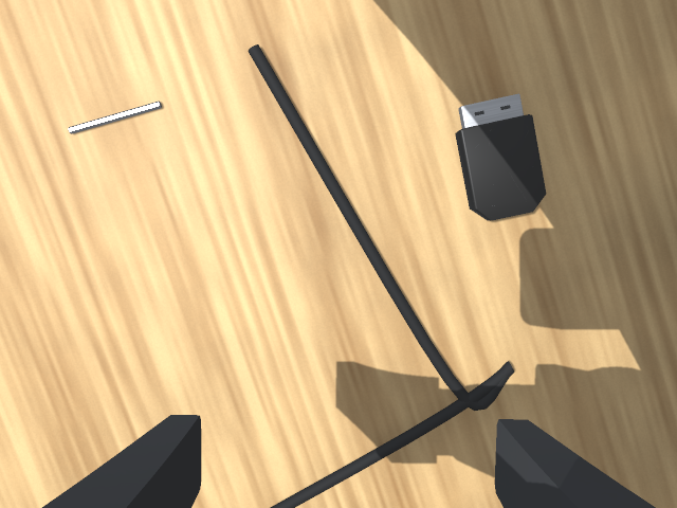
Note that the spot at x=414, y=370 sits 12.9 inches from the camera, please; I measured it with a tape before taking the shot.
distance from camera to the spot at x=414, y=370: 12.9 inches
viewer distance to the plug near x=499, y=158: 11.9 inches
